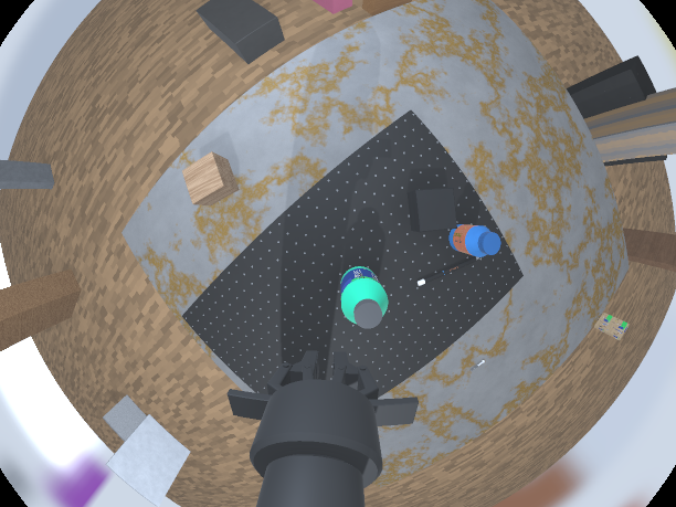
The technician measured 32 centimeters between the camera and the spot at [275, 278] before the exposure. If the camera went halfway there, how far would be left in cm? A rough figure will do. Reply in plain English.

Going by the figure you gave, it's 16 centimeters.

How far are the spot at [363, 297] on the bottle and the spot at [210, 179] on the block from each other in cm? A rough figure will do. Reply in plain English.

It comes to 22 centimeters.

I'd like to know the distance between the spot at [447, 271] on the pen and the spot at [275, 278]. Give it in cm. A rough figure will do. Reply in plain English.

23 centimeters

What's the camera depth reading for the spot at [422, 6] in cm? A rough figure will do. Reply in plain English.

The depth is 26 centimeters.

